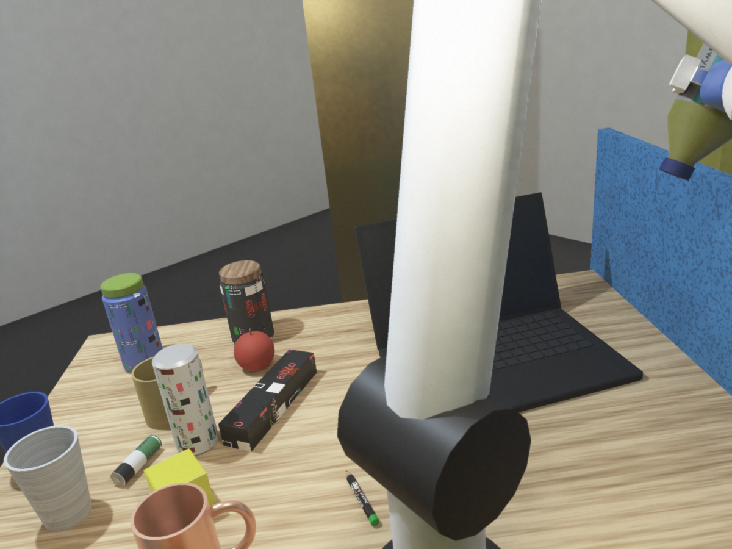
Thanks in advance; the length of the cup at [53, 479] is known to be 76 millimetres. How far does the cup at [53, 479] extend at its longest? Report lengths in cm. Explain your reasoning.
Actual size = 7.6 cm (as stated)
So the length is 7.6 cm.
